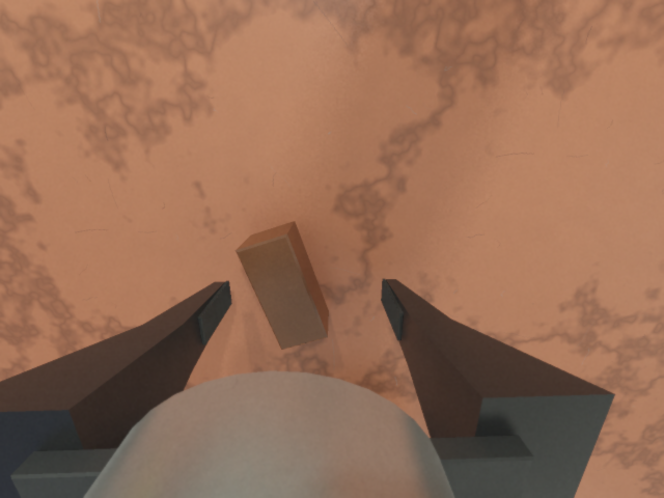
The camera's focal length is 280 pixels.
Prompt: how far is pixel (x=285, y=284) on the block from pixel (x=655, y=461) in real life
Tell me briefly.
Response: Somewhere around 35.4 centimetres.

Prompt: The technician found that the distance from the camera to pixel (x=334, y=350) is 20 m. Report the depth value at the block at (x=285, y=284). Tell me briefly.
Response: Close to 15.1 centimetres.

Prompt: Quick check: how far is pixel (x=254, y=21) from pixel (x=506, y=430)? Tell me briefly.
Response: roughly 19.1 centimetres

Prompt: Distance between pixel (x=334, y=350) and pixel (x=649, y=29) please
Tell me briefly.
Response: Around 25 centimetres.

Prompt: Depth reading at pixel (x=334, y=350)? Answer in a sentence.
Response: I think there's been a mix-up: it looks like 20.3 centimetres, not 20 m.

